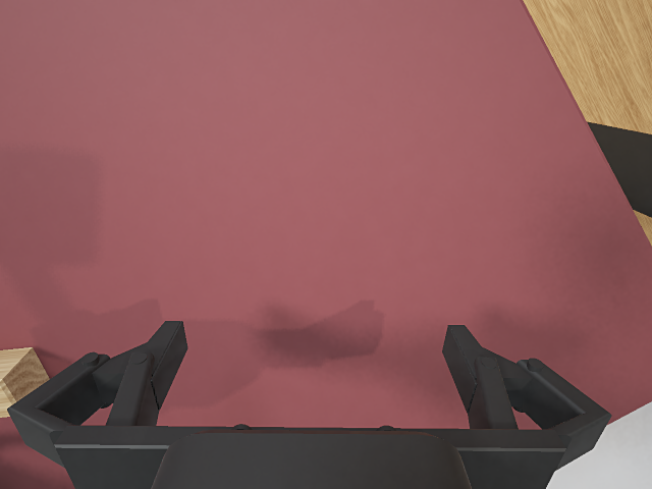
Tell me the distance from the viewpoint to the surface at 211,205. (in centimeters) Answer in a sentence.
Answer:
I'd estimate 15.7 centimetres.
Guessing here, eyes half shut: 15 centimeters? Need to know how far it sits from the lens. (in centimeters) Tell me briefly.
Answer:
15.7 centimetres from the camera.
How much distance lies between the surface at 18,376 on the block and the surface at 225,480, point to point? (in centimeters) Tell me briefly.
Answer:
16 centimetres
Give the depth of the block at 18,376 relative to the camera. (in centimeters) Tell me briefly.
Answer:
Depth: 17.2 centimetres.
